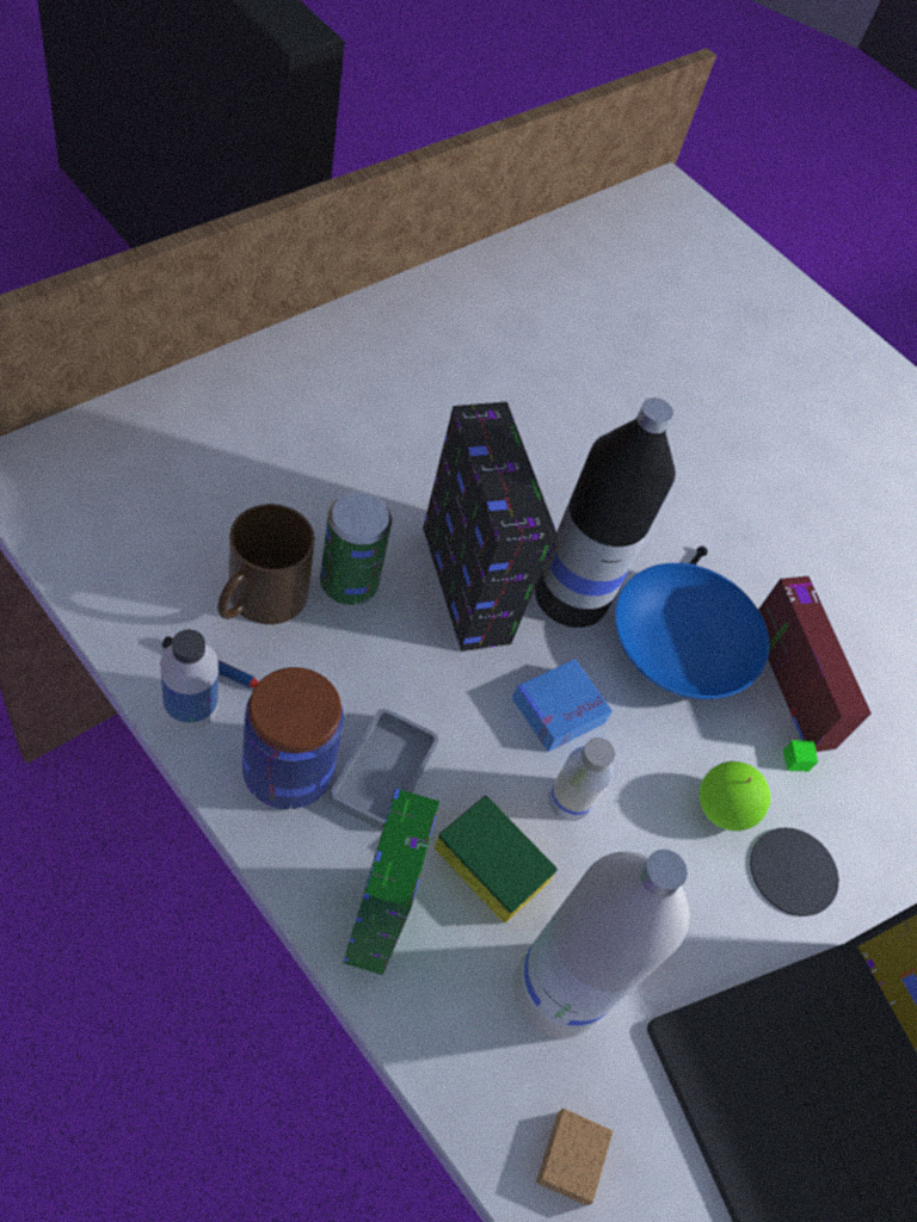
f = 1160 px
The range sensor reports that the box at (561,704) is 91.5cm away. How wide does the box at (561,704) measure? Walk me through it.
Distance ≈ 91.5 cm (given)
Edge pixels: (530, 724), (591, 684)
Size in the image = √((591 - 530)² + (724 - 684)²) = 73 px
Actual size = distance × size in the image / focal length = 91.5 × 73 / 1160 = 5.8 cm
